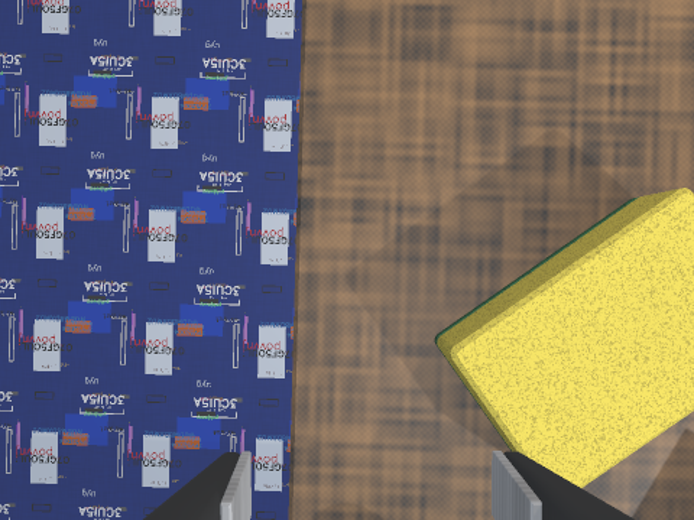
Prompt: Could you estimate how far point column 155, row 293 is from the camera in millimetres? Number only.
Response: 1040

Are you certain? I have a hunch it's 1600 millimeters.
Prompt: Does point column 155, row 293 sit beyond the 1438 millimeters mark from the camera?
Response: No

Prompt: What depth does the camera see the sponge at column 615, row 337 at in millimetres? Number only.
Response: 216

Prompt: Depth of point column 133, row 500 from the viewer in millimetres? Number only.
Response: 1040

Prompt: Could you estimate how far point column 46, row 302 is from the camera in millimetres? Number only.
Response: 1037

